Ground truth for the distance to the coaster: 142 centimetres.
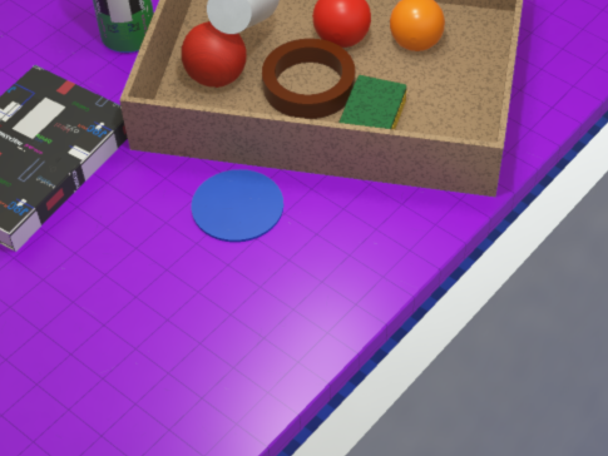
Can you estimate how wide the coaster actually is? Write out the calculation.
Distance = 142.0 cm, as given
Edge pixels: (192, 206), (282, 206)
Apparent span = 282 - 192 = 90 px
Focal length ~ 1180 px
Physical span = distance * apparent span / focal length = 142.0 * 90 / 1180 = 10.8 cm
